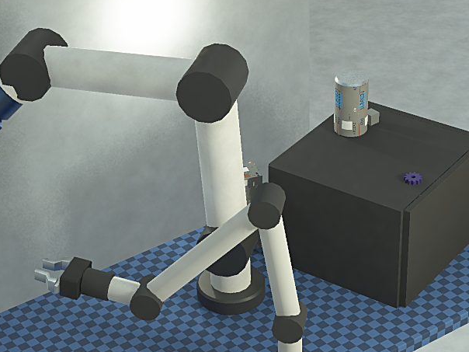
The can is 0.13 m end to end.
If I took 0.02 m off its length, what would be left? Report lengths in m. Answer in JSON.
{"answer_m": 0.11}
